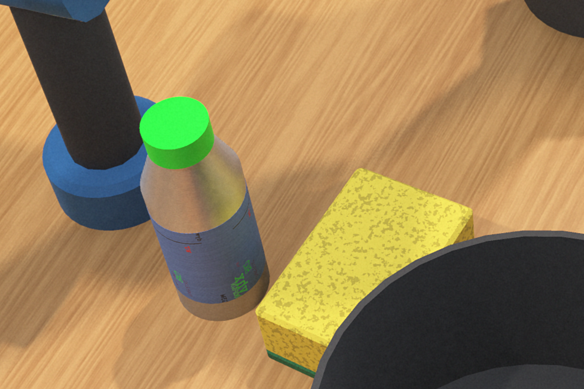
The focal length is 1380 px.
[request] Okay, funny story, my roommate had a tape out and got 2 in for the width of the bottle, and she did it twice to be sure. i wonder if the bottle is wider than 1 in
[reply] Yep.
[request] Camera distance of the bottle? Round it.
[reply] 27 in.
